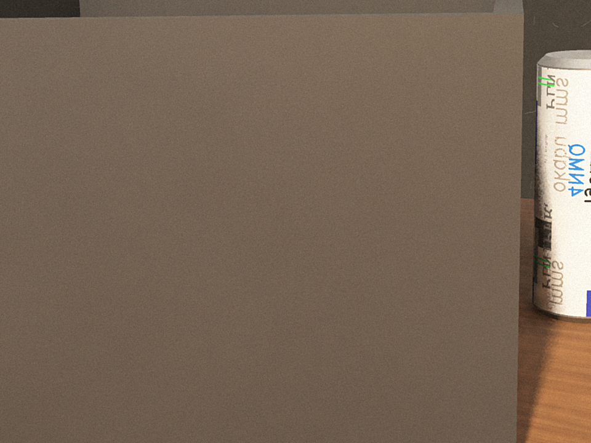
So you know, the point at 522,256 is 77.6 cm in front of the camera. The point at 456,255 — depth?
44.9 cm
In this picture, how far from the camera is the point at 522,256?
77.6 cm
